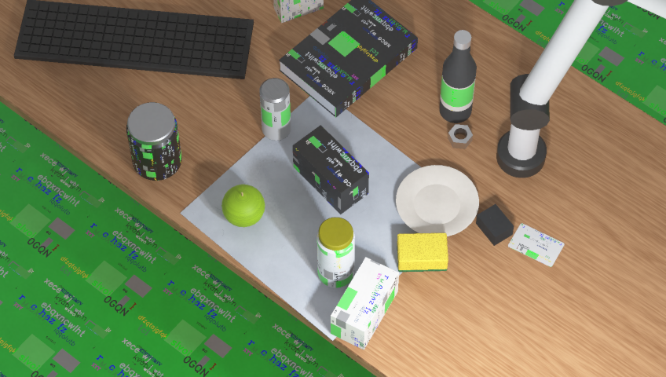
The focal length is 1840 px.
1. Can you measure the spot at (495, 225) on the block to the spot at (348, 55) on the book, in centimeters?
44 cm
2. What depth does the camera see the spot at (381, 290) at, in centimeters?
311 cm
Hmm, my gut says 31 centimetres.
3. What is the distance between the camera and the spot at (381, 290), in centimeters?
311 cm
